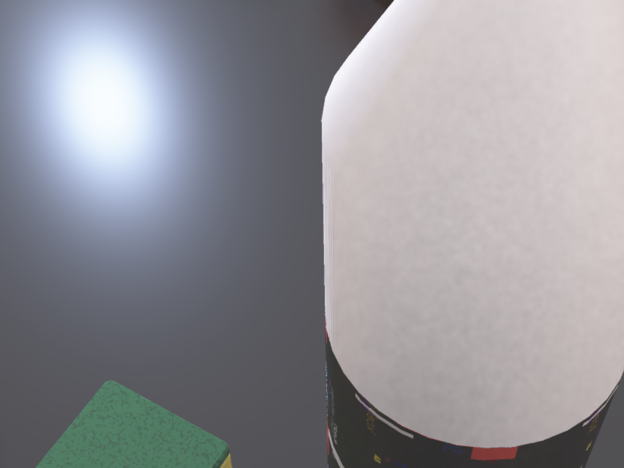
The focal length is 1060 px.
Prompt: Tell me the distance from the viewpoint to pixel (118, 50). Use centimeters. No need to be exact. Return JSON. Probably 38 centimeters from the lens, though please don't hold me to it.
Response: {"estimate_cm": 61}

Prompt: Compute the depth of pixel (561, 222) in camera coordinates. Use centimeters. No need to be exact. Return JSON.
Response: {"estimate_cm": 22}

